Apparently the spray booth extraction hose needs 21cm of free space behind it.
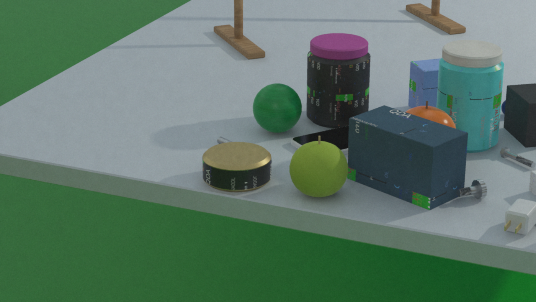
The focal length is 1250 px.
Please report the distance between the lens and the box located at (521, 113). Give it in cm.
166cm
